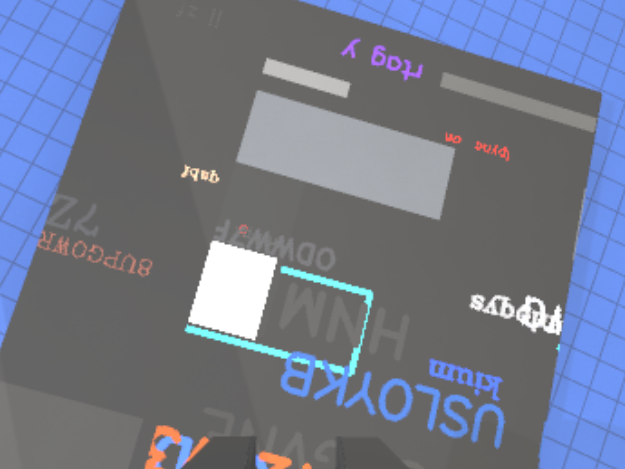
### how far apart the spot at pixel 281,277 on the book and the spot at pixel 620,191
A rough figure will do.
13cm

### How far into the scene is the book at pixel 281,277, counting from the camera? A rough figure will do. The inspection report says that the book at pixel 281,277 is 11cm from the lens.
11cm

